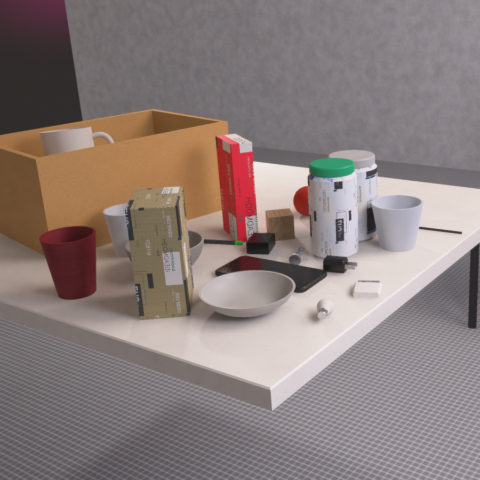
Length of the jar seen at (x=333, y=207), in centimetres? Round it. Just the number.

15

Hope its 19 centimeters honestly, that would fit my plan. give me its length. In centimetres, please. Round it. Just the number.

15

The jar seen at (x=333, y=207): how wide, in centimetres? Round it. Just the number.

7

